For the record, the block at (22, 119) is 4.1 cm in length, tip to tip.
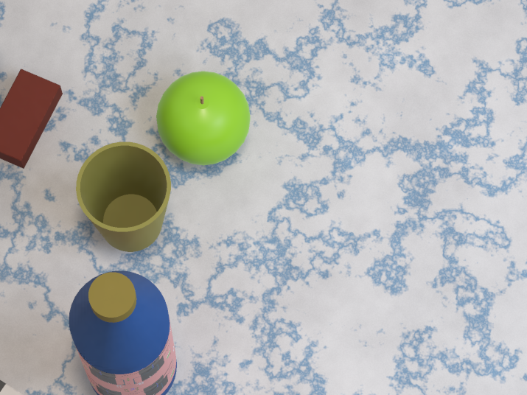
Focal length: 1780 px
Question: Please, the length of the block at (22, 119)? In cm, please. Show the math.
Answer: Real size = 4.1 cm (from the question)
There's nothing to calculate: the length is 4.1 cm.
